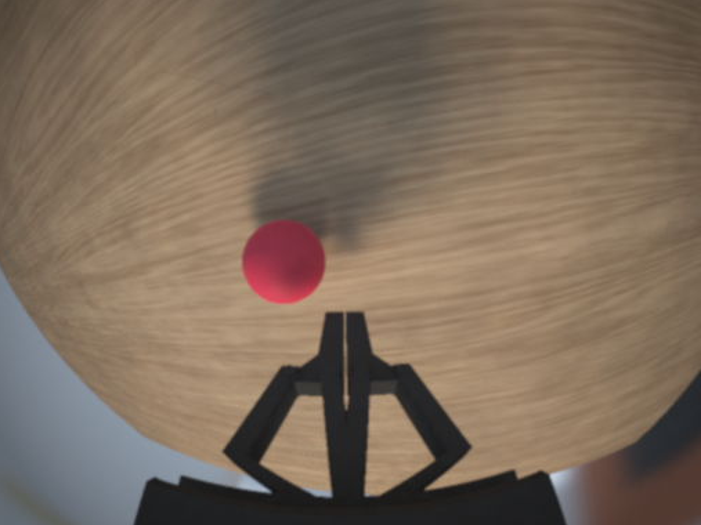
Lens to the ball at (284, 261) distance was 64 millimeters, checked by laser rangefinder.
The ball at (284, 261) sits 64 millimeters from the camera.
